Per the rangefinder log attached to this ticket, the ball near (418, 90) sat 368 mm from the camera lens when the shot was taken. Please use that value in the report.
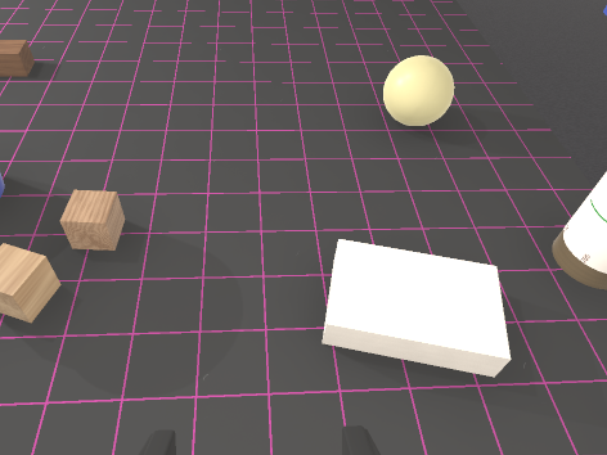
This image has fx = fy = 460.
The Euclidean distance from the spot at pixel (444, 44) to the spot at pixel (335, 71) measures 141 mm.
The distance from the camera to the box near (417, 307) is 258 mm.
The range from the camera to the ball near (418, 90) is 368 mm.
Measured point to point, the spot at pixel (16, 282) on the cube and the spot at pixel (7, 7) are 424 mm apart.
